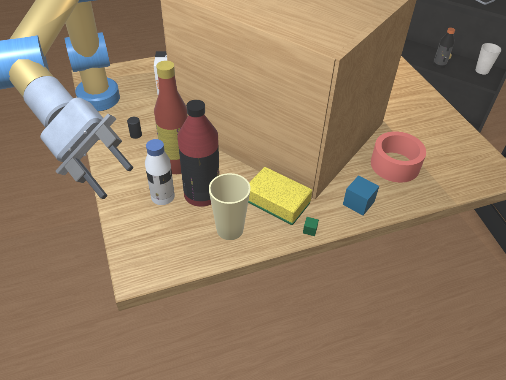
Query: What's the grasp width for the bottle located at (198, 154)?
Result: 67 mm
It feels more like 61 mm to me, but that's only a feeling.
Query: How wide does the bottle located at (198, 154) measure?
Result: Close to 67 mm.
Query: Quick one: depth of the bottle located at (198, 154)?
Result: Estimated at 835 mm.
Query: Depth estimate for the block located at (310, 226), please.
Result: Around 876 mm.
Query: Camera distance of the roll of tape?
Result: It's about 1034 mm away.
